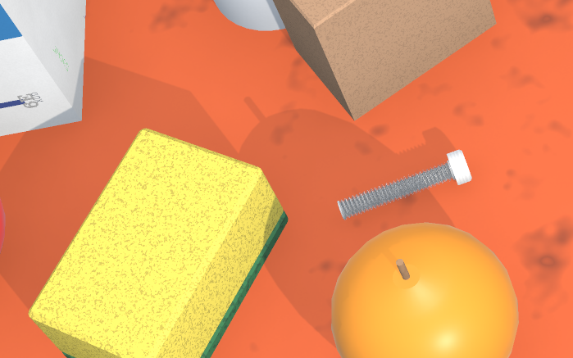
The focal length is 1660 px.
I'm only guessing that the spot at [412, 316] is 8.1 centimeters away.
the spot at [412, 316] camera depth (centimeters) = 53.5
